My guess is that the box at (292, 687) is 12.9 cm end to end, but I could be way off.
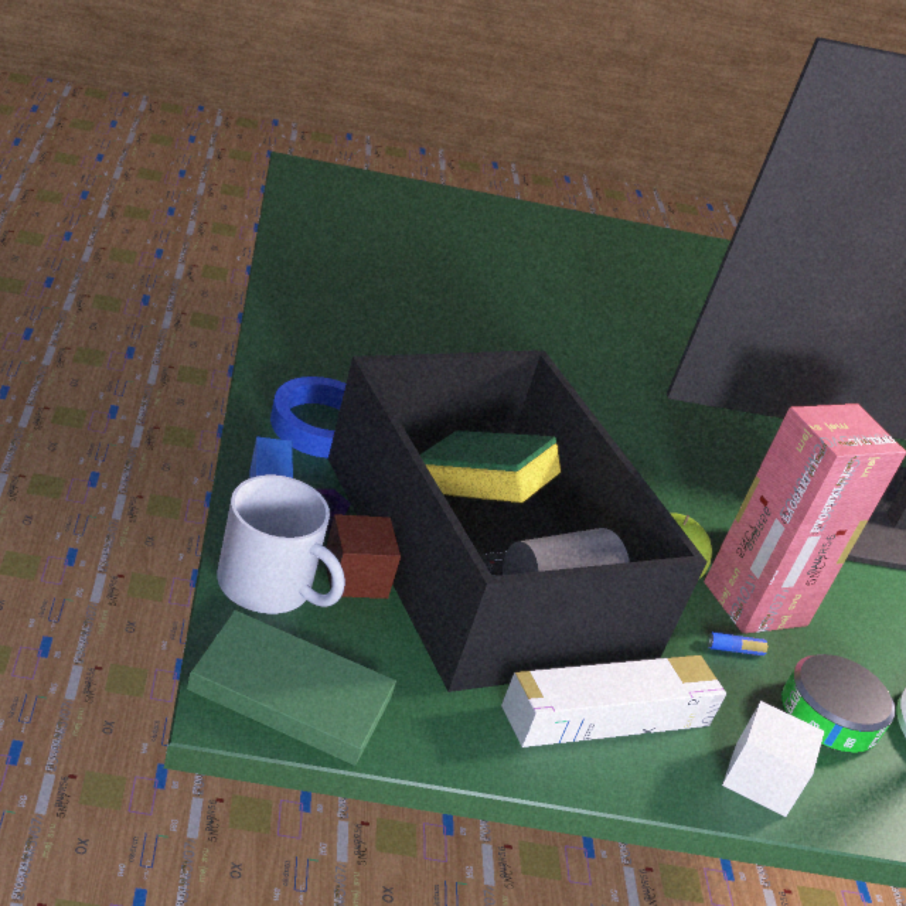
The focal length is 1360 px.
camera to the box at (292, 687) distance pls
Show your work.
Actual span ≈ 14.3 cm
Opposite edges: (208, 647), (377, 724)
Span in pixels = √((377 − 208)² + (724 − 647)²) = 186 px
Distance = focal length × actual span / span in pixels = 1360 × 14.3 / 186 = 104.6 cm
